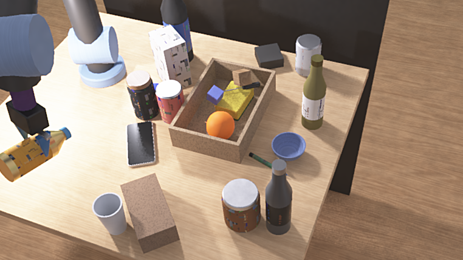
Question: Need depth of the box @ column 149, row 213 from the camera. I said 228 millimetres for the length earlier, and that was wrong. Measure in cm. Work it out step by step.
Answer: Physical size ≈ 17.9 cm
Endpoints: (137, 178), (161, 246)
Size in pixels = √((161 - 137)² + (246 - 178)²) = 72 px
Focal length ≈ 500 px
Depth = focal length × physical size / size in pixels = 500 × 17.9 / 72 = 124.3 cm
